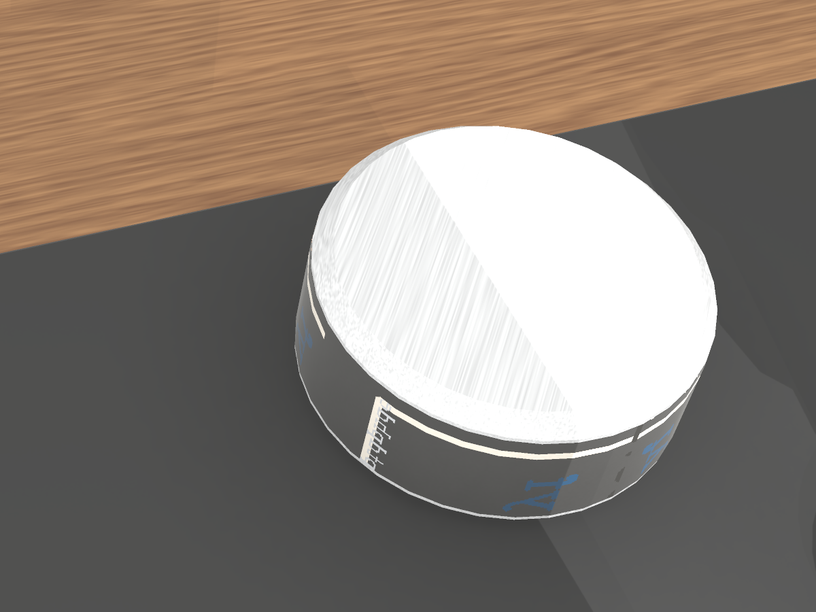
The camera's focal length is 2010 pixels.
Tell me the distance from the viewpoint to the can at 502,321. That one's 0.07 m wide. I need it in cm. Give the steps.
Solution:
True size = 7.0 cm (as stated)
Opposite edges: (304, 273), (701, 372)
Apparent size = √((701 − 304)² + (372 − 273)²) = 409 px
Depth = focal length × true size ÷ apparent size = 2010 × 7.0 ÷ 409 = 34.4 cm
